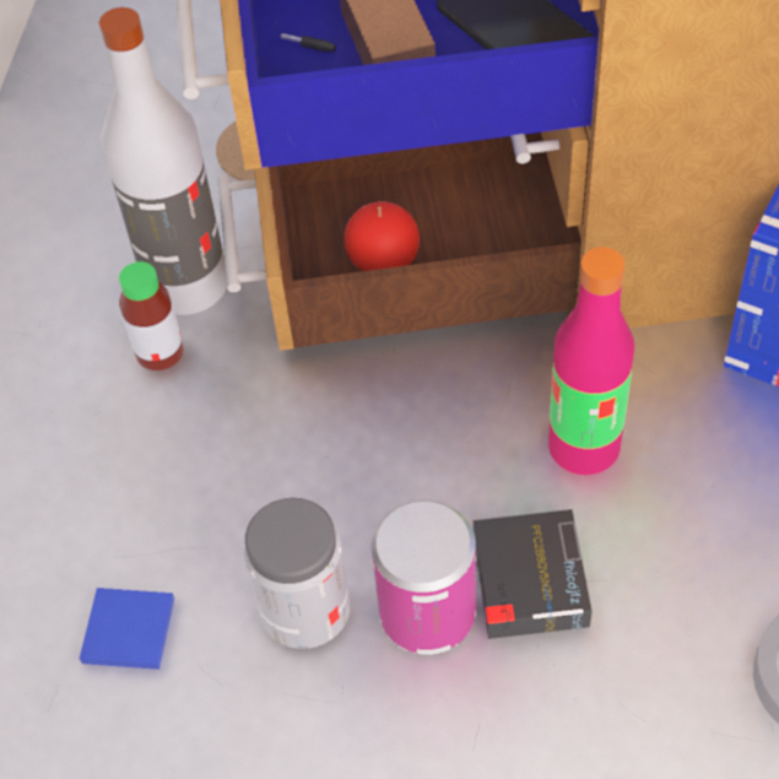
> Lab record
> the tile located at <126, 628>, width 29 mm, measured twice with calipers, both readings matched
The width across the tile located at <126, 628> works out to 29 mm.
